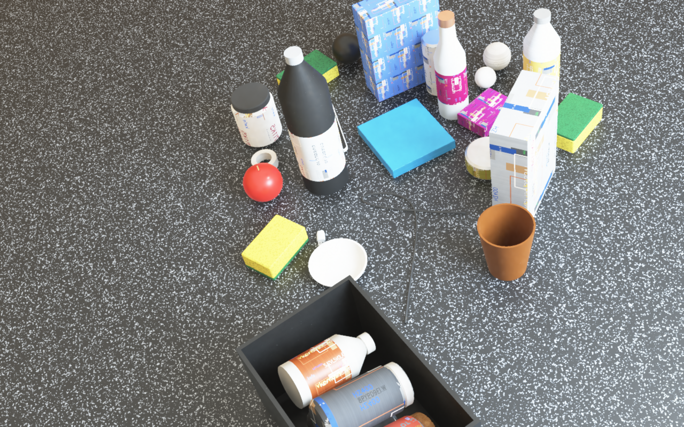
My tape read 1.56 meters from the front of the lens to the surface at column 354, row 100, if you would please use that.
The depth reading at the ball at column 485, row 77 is 1.49 meters.
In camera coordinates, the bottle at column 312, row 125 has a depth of 1.3 meters.
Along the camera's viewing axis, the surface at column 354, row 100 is 1.56 meters out.
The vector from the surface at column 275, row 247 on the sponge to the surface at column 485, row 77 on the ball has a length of 0.5 meters.
